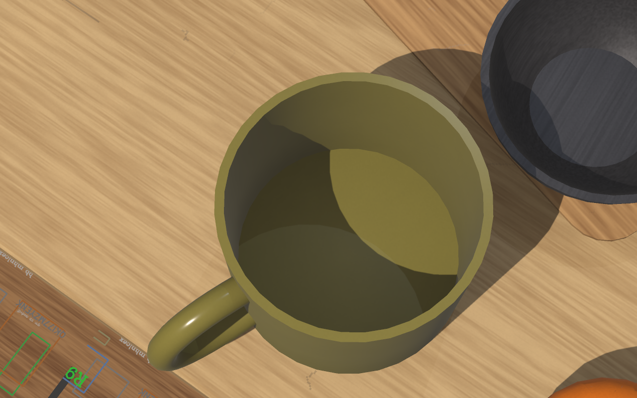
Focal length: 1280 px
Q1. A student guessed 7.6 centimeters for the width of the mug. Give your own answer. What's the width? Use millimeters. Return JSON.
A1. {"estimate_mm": 82}

